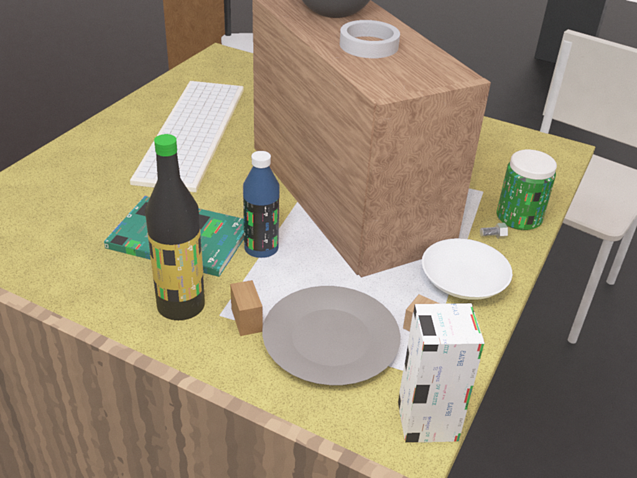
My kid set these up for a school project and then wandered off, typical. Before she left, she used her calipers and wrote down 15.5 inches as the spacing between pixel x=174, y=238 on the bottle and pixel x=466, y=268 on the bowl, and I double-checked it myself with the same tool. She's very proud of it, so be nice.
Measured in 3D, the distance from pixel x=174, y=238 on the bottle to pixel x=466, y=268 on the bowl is 15.5 inches.
